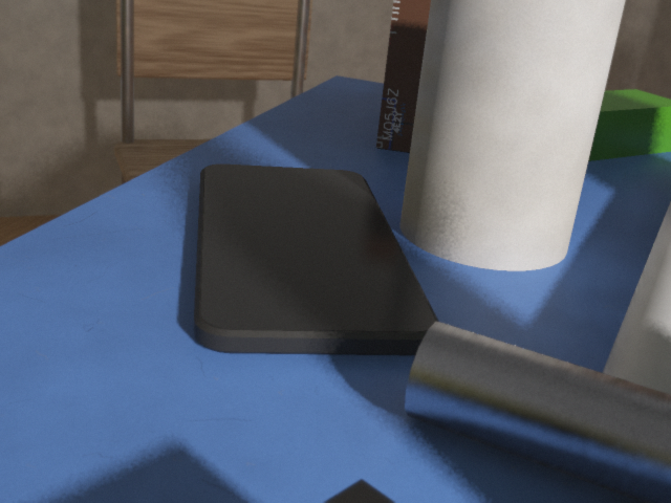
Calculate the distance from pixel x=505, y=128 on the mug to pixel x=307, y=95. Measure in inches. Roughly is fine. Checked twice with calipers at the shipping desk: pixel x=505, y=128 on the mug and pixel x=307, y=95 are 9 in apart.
9

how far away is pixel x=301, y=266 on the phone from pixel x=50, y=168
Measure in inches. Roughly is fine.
75

